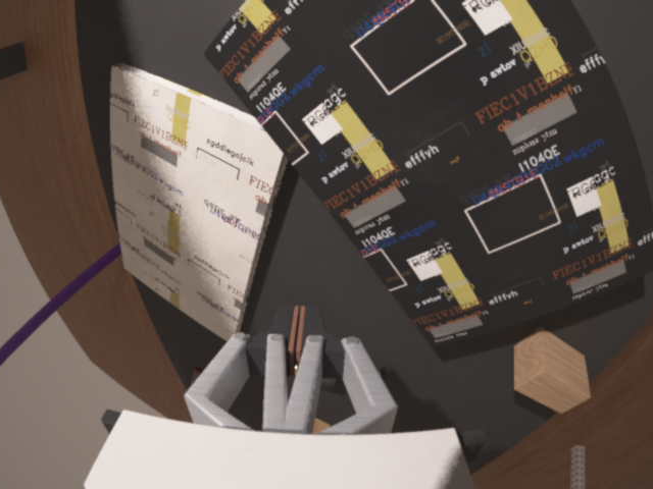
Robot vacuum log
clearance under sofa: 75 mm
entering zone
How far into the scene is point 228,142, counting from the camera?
Approximately 193 mm.
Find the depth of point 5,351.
Close to 911 mm.
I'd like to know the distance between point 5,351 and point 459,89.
I'd say 1746 mm.
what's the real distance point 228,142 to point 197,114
Around 29 mm.
